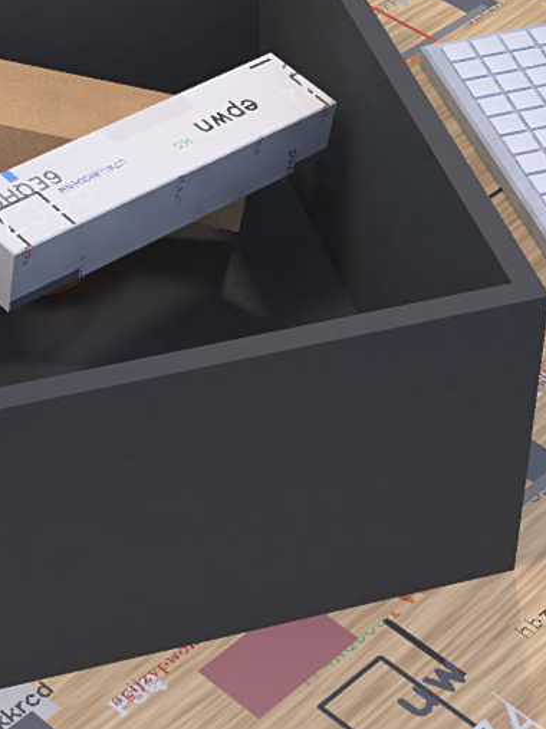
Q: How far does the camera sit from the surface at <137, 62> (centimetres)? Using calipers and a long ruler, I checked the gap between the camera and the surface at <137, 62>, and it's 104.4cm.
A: 104.4cm
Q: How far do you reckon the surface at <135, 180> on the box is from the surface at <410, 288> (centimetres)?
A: 12.4cm
